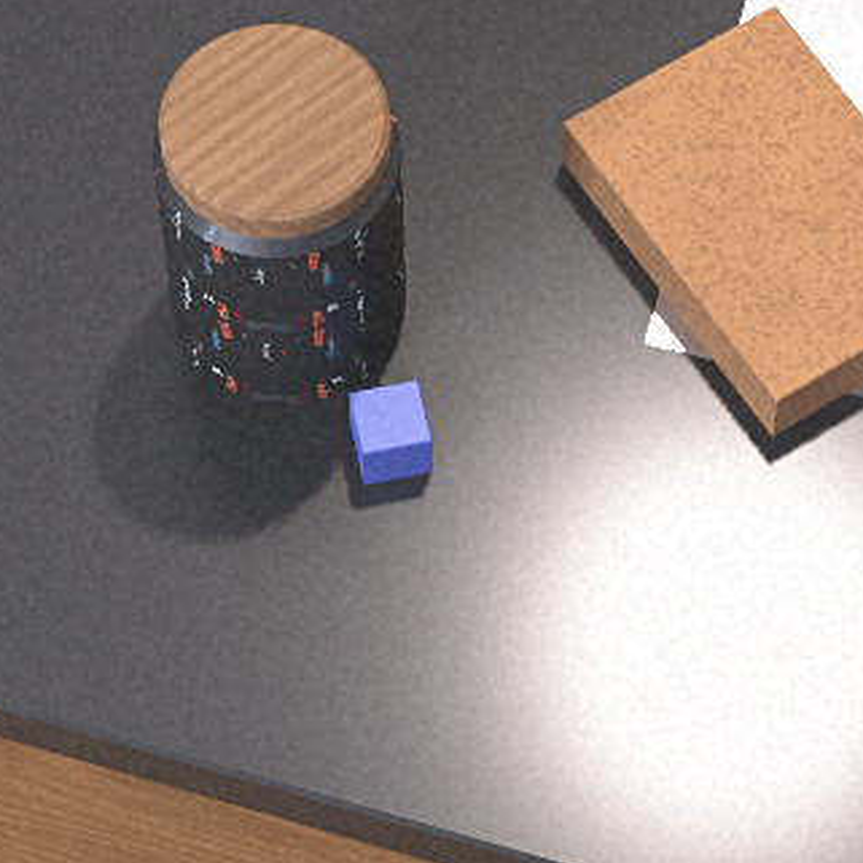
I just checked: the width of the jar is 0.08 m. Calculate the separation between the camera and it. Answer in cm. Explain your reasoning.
Real span ≈ 8.0 cm (your figure)
Endpoints: (161, 217), (403, 209)
Apparent span = √((403 − 161)² + (217 − 209)²) = 242 px
Focal length ≈ 4370 px
Depth = focal length × real span ÷ apparent span = 4370 × 8.0 ÷ 242 = 144.5 cm
